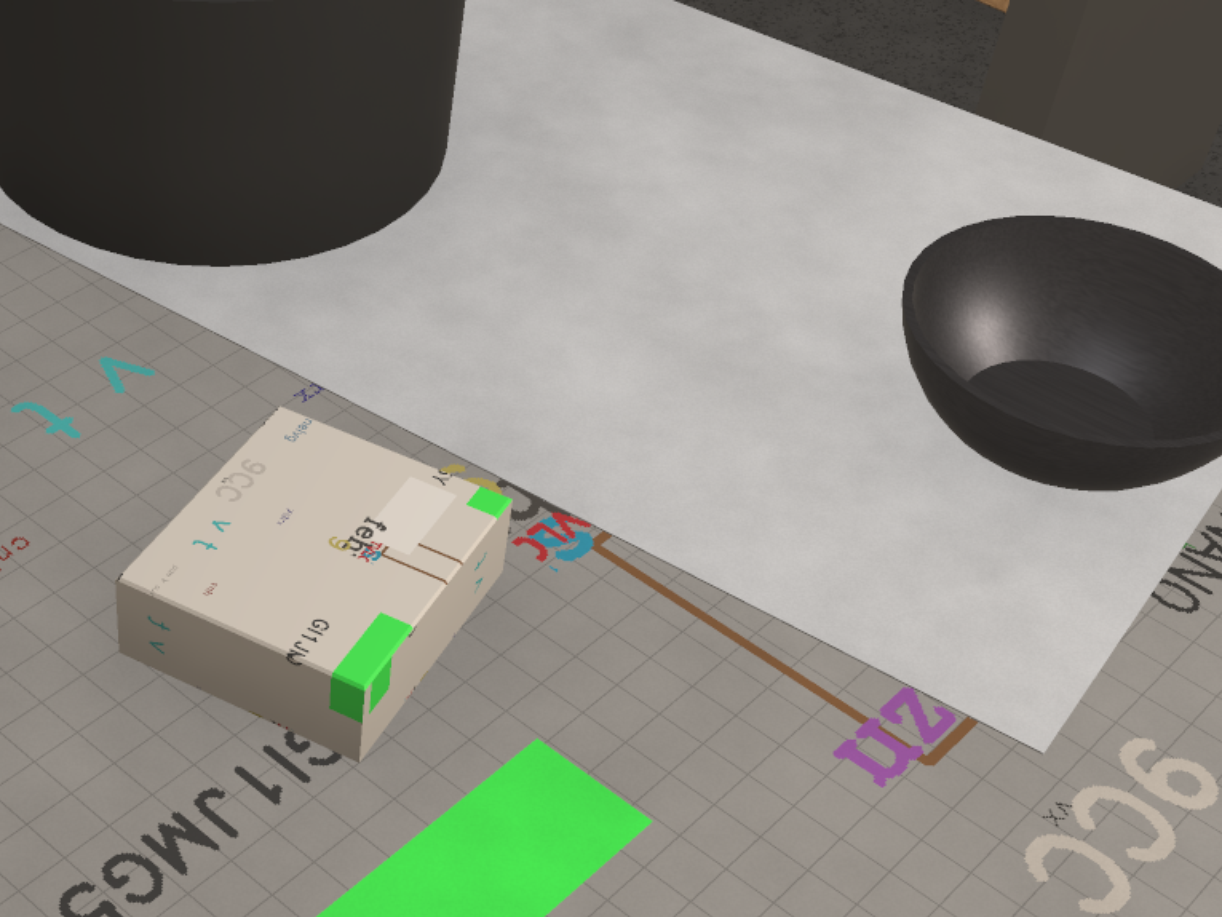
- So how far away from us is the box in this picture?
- 51.4 centimeters
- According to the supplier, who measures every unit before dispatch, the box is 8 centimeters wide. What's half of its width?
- 4 centimeters
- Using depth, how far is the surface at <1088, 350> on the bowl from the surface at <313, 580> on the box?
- 28.1 centimeters
